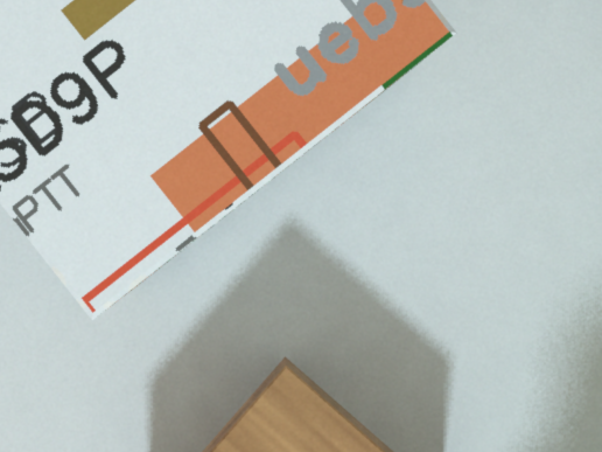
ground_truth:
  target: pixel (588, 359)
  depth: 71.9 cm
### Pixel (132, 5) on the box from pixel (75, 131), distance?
about 1.8 cm

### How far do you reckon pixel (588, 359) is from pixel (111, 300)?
about 18.7 cm

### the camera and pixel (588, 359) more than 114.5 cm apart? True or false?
false

